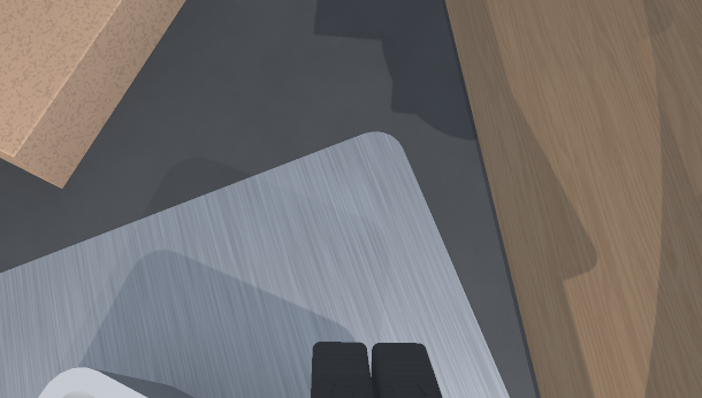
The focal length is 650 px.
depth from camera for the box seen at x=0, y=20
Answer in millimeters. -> 324
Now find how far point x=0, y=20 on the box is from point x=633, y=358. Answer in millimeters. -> 1062
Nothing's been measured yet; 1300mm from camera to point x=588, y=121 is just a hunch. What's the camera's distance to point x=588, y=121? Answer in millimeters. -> 1247
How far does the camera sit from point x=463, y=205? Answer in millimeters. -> 296
